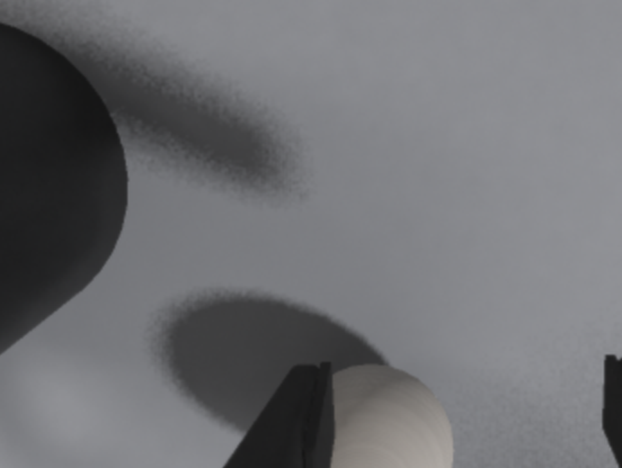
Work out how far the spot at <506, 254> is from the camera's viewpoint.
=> about 231 mm
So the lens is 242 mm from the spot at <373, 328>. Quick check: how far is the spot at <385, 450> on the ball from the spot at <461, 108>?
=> about 88 mm
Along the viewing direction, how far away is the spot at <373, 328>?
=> 242 mm
